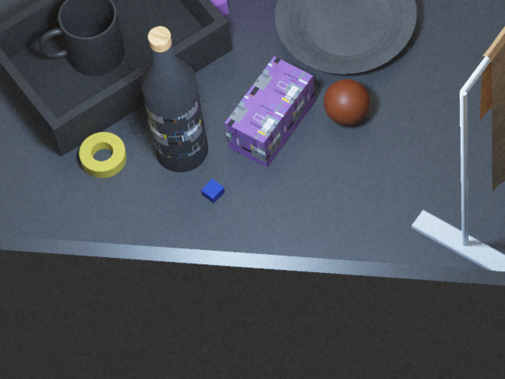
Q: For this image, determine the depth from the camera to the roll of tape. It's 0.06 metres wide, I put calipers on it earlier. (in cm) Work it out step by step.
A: Actual span ≈ 6.0 cm (from the question)
Opposite edges: (80, 160), (124, 149)
Span in the image = √((124 - 80)² + (160 - 149)²) = 45 px
Focal length ≈ 2540 px
Distance = focal length · actual span / span in the image = 2540 · 6.0 / 45 = 338.7 cm
